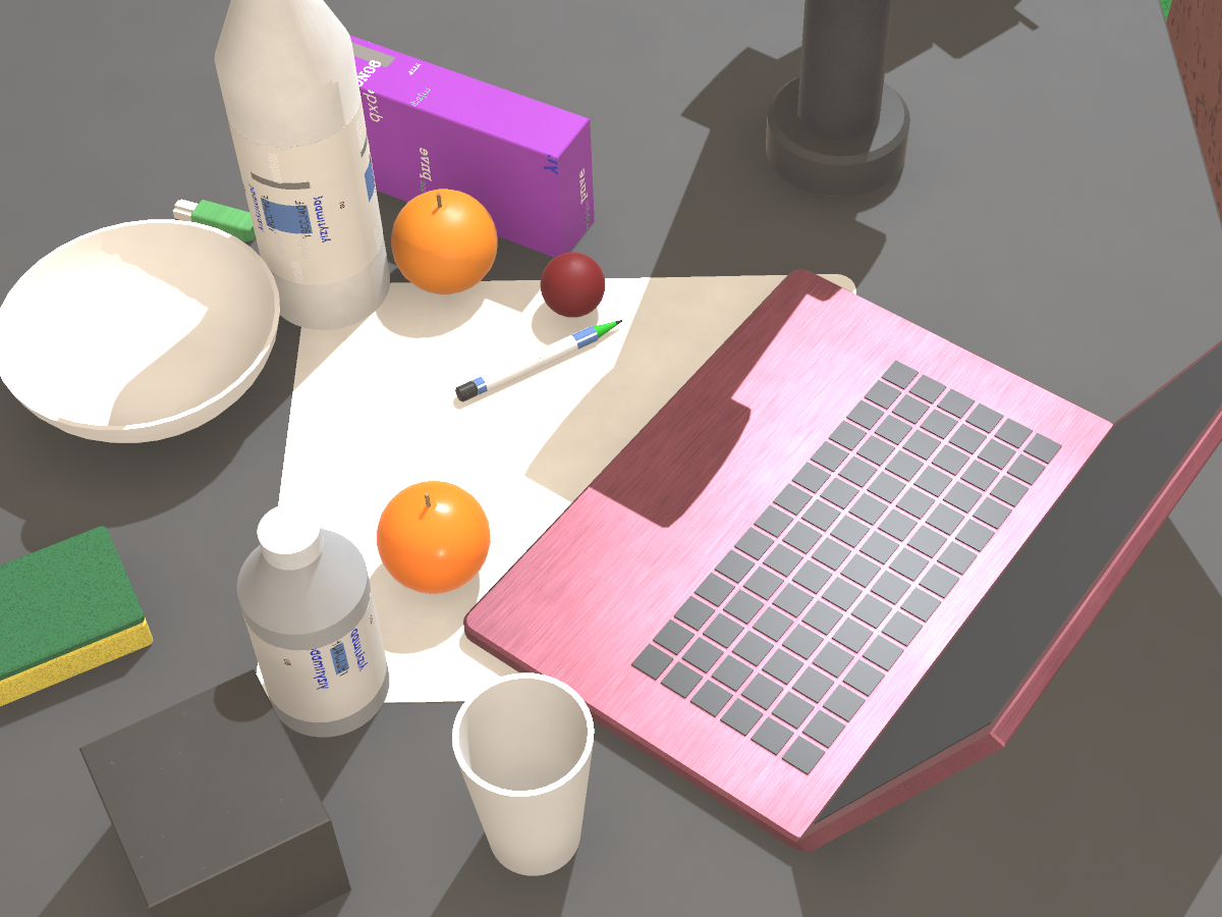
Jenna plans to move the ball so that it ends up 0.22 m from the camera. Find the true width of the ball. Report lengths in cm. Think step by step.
Depth ≈ 116.1 cm
Endpoints: (541, 285), (604, 285)
Size in pixels = 604 - 541 = 63 px
Focal length ≈ 1920 px
True size = depth * size in pixels / focal length = 116.1 * 63 / 1920 = 3.8 cm
